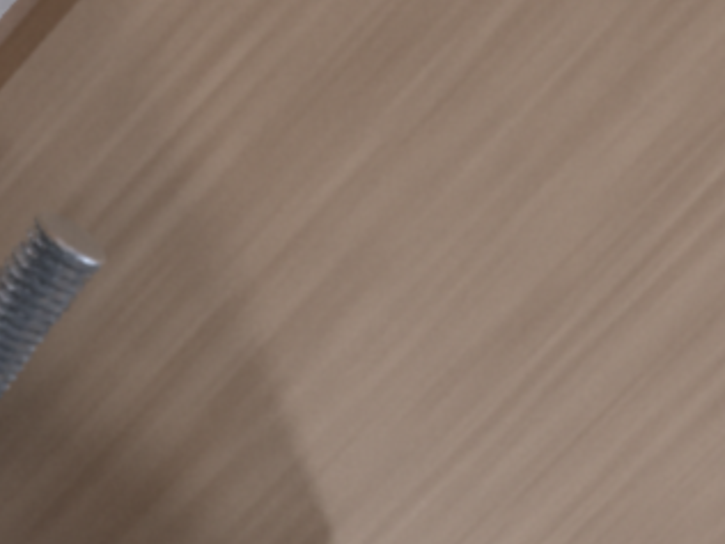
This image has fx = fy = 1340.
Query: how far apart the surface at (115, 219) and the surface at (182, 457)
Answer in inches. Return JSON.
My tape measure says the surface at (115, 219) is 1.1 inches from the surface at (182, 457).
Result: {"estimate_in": 1.1}
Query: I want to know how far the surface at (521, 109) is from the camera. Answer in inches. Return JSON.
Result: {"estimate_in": 5.4}
